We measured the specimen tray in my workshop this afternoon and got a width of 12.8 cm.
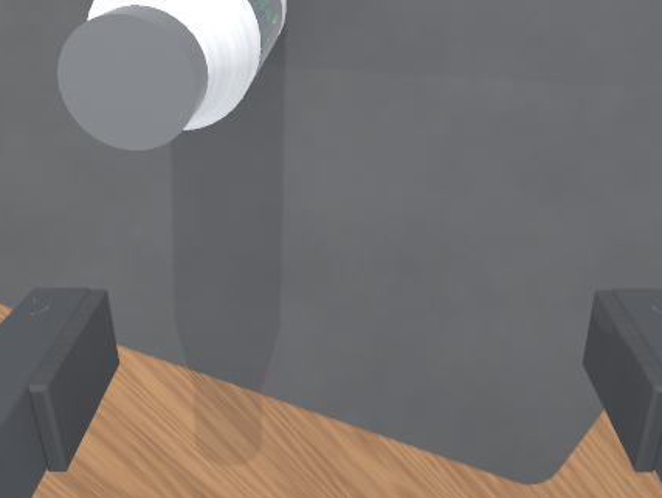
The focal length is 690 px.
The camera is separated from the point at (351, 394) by 34.5 cm.
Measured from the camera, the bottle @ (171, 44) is 14.6 cm away.
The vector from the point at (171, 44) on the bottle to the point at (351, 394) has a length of 23.4 cm.
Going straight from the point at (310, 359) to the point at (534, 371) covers 10.8 cm.
